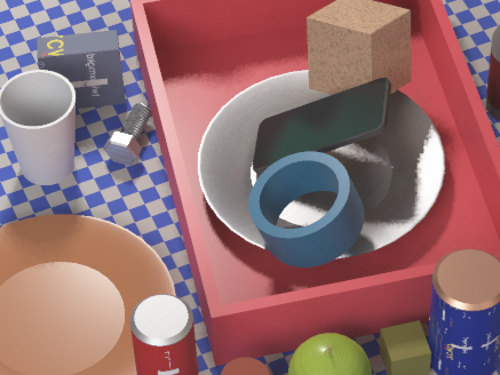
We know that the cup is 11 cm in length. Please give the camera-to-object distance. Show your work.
Actual size ≈ 11.0 cm, as given
Endpoints: (36, 70), (36, 183)
Size in pixels = 183 − 70 = 113 px
Focal length ≈ 1990 px
Distance = focal length × actual size ÷ size in pixels = 1990 × 11.0 ÷ 113 = 193.7 cm
